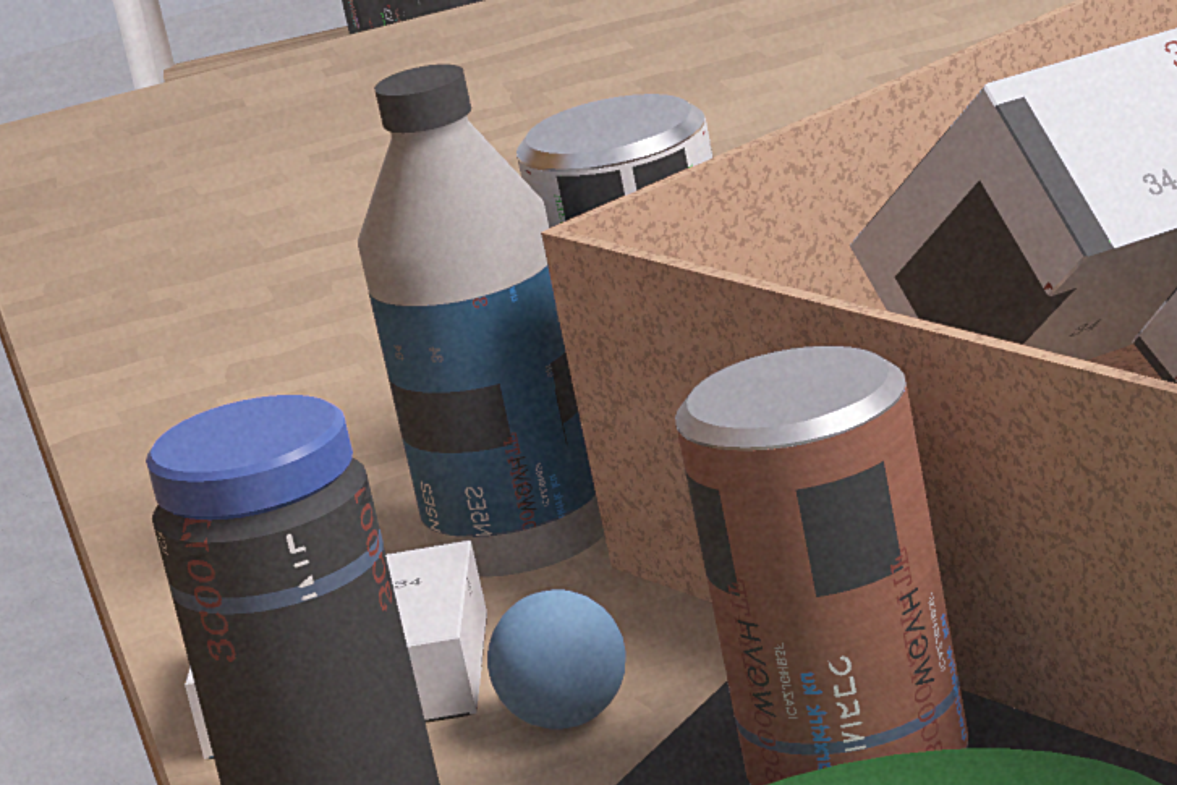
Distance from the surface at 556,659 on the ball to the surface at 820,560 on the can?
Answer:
13 cm
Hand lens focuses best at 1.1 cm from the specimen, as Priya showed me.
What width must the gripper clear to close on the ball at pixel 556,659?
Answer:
4 cm
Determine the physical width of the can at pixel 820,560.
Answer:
7 cm
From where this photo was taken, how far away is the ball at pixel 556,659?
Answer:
129 cm
